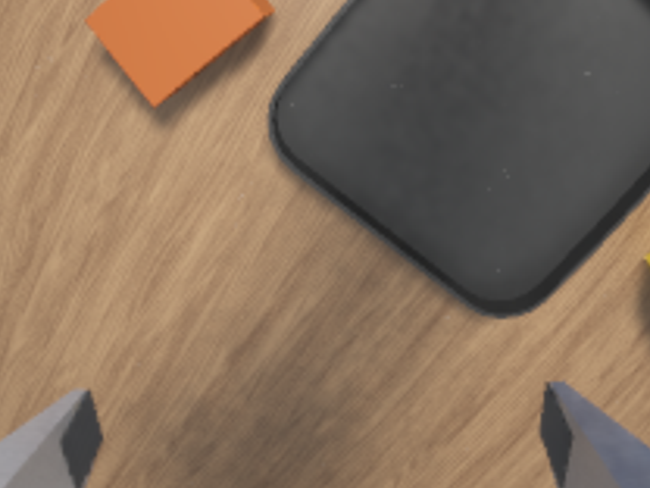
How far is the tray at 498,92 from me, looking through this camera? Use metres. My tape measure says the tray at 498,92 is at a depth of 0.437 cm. Roughly 0.437 metres. The 0.437 cm figure must have the wrong number or unit.
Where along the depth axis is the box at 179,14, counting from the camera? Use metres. approximately 0.379 metres
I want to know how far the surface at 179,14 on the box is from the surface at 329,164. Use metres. approximately 0.149 metres
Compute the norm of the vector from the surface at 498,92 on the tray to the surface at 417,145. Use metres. approximately 0.067 metres
